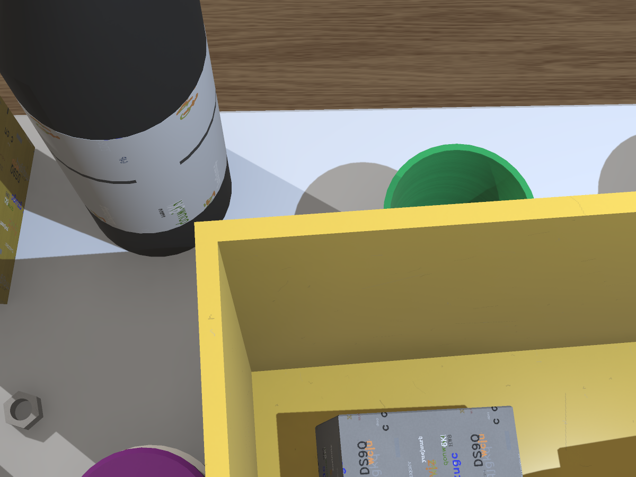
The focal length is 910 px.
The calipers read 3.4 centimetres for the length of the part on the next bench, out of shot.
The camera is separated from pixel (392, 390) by 45 centimetres.
